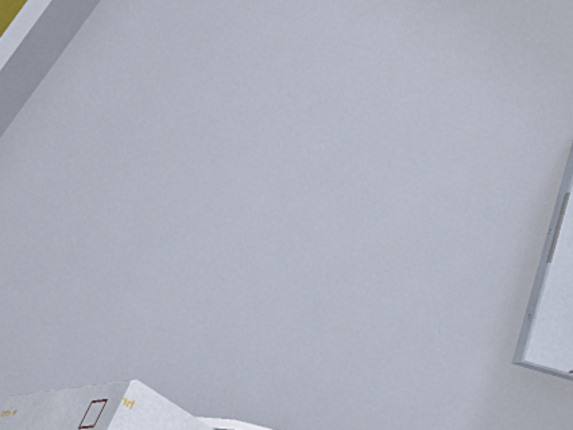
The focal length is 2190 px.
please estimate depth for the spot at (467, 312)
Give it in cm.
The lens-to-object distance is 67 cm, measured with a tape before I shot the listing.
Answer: 67 cm
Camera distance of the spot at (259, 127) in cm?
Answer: 67.4 cm
